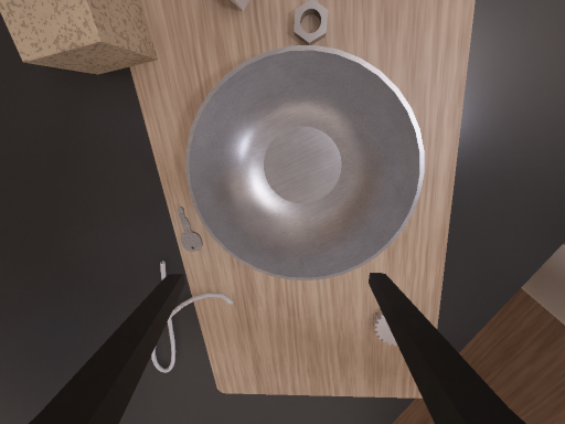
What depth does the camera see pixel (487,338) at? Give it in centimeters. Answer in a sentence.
Seen from the camera, pixel (487,338) lies at a depth of 55.9 cm.
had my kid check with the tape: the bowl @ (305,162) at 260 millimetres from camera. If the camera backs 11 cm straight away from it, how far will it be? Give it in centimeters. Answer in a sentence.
It works out to 37 cm.
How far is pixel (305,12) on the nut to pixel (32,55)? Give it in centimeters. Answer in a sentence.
A string stretched from pixel (305,12) on the nut to pixel (32,55) would measure 19.8 cm.
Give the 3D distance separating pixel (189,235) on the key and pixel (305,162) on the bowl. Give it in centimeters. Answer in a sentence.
Measured point to point, pixel (189,235) on the key and pixel (305,162) on the bowl are 15.4 cm apart.
